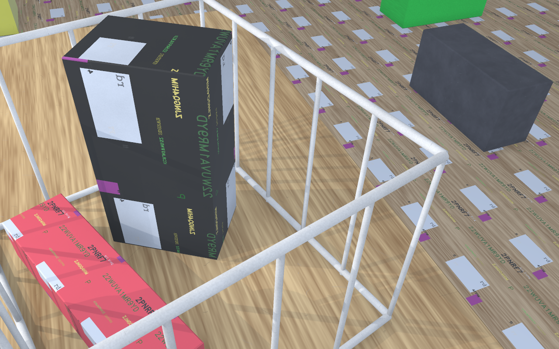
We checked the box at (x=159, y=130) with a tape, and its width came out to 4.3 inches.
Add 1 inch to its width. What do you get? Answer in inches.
5.3 inches
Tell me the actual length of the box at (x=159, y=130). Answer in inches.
roughly 7.2 inches
